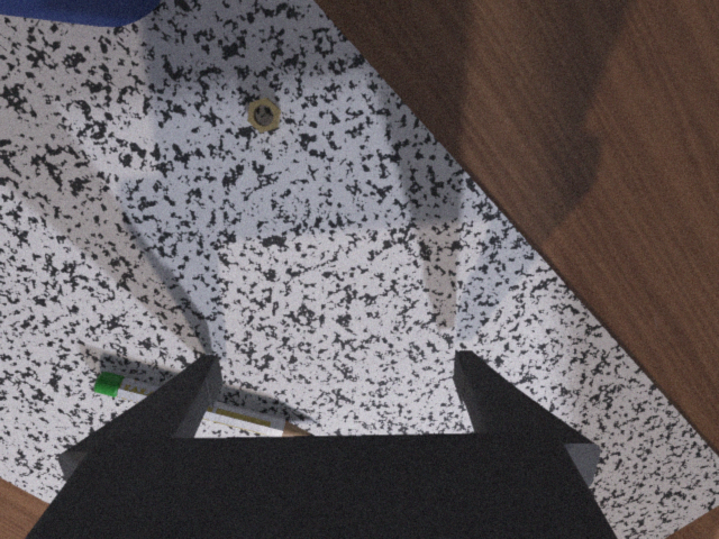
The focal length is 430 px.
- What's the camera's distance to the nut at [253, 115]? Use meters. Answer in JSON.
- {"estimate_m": 0.14}
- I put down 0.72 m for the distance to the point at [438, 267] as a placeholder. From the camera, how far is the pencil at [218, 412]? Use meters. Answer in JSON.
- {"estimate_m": 0.18}
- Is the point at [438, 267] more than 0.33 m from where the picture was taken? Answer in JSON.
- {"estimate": false}
